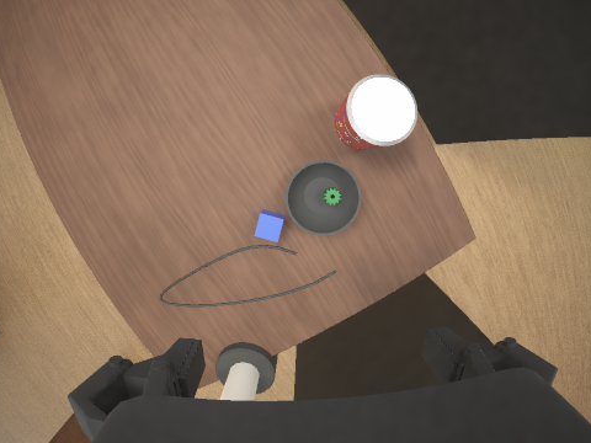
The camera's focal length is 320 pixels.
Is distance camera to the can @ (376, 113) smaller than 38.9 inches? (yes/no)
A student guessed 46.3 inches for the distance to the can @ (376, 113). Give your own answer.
Yes
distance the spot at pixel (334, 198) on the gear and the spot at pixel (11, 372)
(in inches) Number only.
107.3
